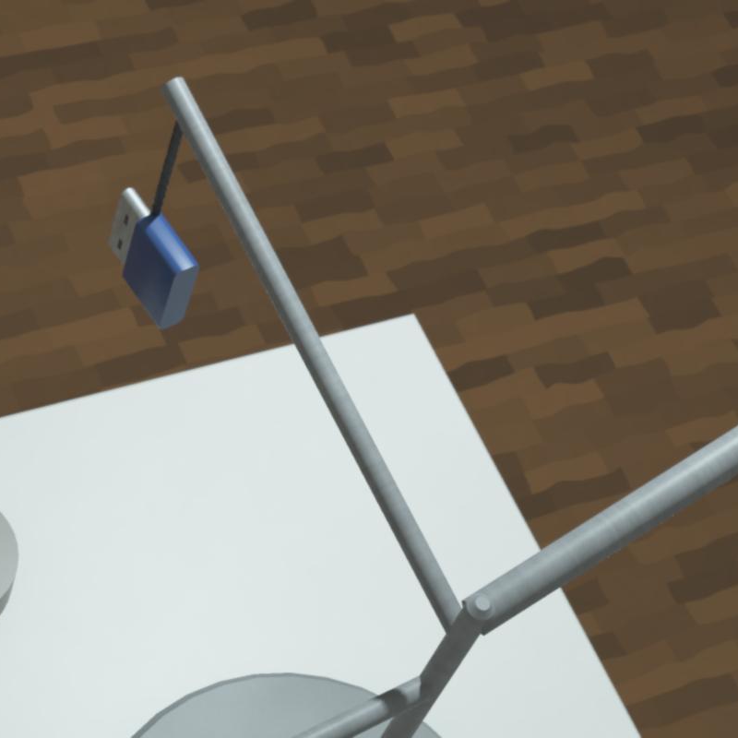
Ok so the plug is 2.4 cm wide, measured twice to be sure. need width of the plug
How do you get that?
Physical span = 2.4 cm (as stated)
So the width is 2.4 cm.
